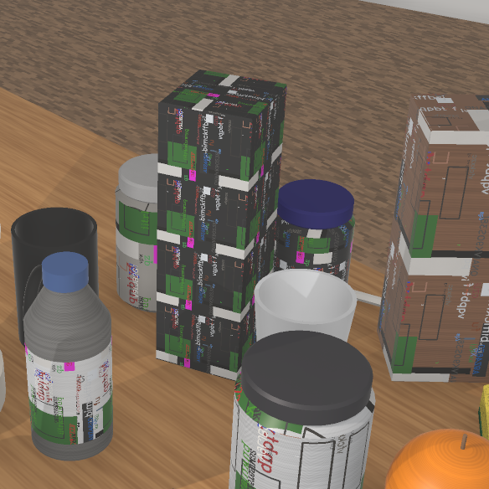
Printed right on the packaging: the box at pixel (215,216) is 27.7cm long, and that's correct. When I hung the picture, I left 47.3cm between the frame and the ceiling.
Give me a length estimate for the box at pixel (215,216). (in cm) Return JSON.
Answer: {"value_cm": 27.7}
